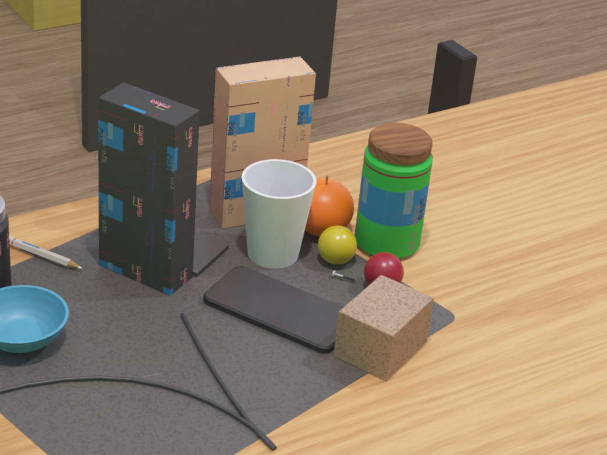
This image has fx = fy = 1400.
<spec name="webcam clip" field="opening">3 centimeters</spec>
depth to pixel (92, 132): 277 centimeters
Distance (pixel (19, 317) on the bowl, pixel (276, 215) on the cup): 27 centimeters
